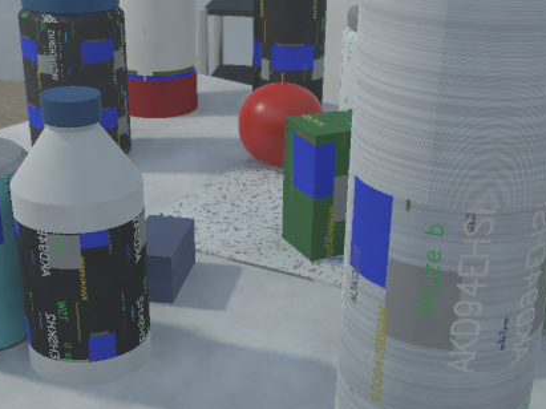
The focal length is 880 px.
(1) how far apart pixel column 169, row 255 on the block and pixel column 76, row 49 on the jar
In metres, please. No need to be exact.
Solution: 0.26
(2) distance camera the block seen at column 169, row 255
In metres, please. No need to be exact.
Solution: 0.55
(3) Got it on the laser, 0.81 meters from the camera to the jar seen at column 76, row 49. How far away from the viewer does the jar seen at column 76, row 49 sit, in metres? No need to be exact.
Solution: 0.81
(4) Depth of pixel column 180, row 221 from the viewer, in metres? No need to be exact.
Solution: 0.66
